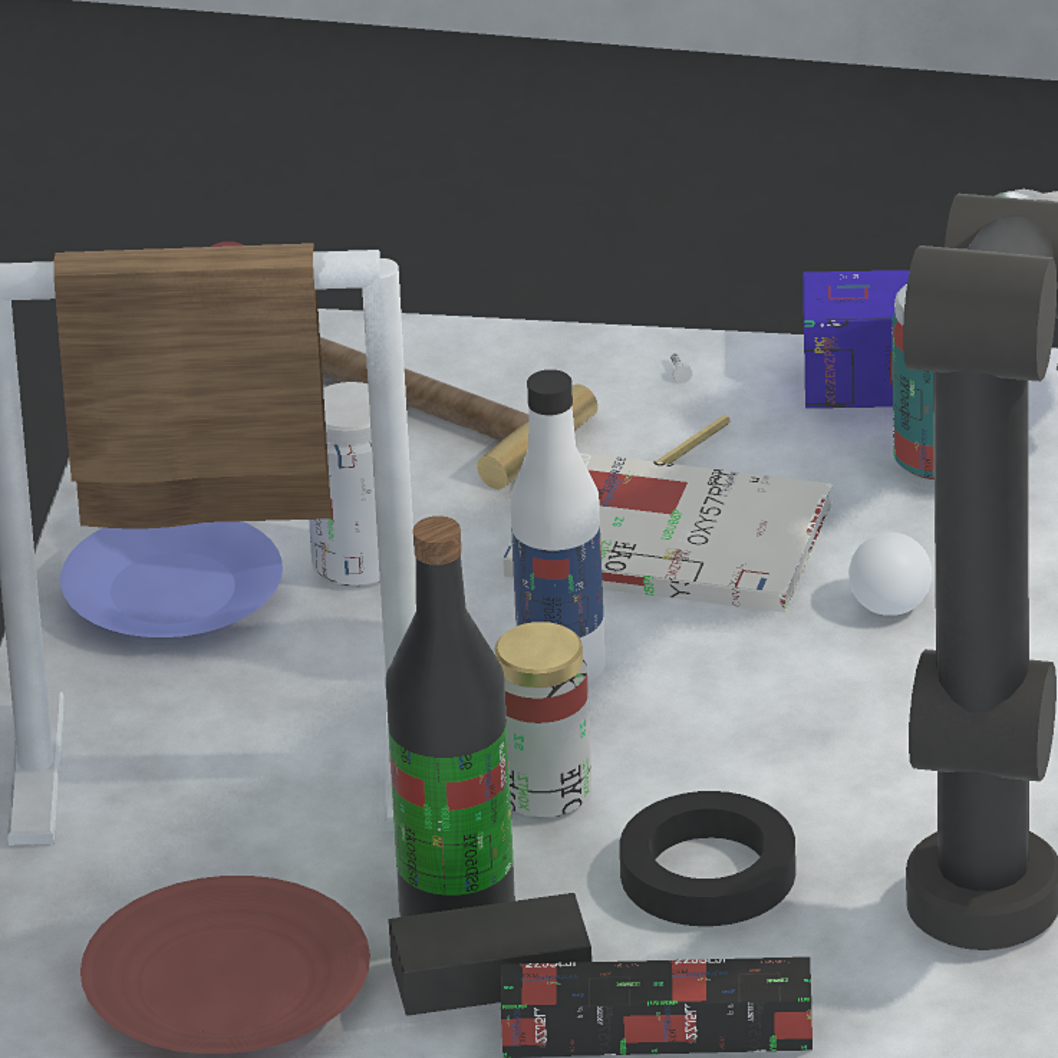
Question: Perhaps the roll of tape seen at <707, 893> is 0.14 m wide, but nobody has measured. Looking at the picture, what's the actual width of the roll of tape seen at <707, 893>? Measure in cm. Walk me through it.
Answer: Depth: about 479.8 cm
Opposite edges: (620, 858), (794, 858)
Size in pixels = 794 - 620 = 174 px
Focal length: about 7340 px
Actual size = depth * size in pixels / focal length = 479.8 * 174 / 7340 = 11.4 cm
